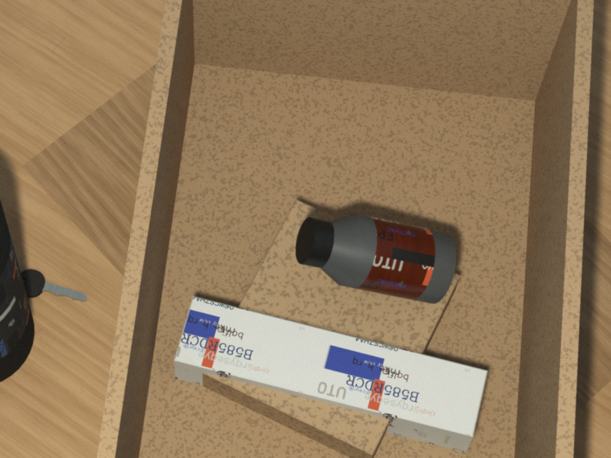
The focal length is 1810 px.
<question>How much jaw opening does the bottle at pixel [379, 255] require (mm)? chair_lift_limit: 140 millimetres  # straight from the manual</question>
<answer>approximately 46 millimetres</answer>
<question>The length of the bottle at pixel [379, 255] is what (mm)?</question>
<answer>approximately 102 millimetres</answer>
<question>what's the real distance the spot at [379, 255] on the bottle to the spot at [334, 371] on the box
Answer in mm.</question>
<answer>approximately 82 millimetres</answer>
